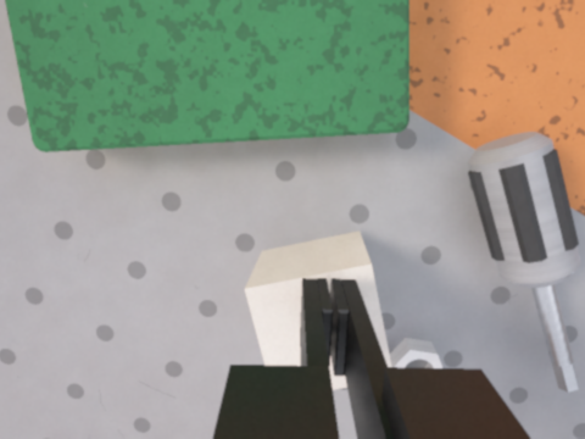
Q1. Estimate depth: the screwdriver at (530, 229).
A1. Approximately 11.2 cm.

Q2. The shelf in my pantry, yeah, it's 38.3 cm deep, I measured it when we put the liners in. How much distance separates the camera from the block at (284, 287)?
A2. Approximately 10.9 cm.

